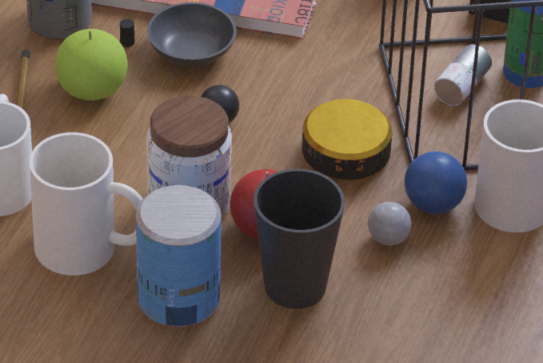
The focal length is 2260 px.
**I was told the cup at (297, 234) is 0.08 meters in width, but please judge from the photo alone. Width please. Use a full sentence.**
The width of the cup at (297, 234) is 0.07 meters.

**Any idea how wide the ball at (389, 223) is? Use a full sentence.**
Width-wise, the ball at (389, 223) comes in at 0.04 meters.

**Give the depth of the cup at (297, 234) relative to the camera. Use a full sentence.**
The camera depth at the cup at (297, 234) is 1.94 meters.

